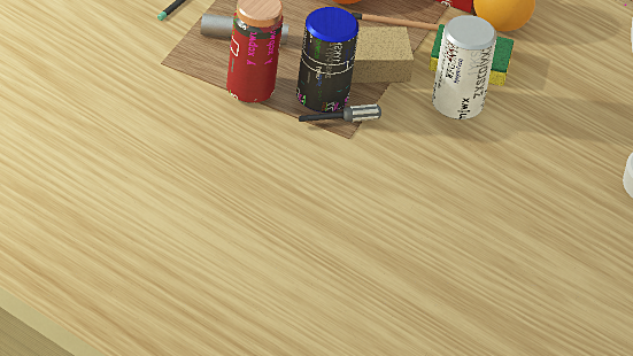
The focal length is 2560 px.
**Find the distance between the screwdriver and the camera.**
10.3 feet

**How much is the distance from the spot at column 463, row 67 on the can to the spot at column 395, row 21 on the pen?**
0.7 feet

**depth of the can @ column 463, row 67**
10.3 feet

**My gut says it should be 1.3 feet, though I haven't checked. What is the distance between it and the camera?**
10.3 feet

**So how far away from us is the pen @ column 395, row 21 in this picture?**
10.9 feet

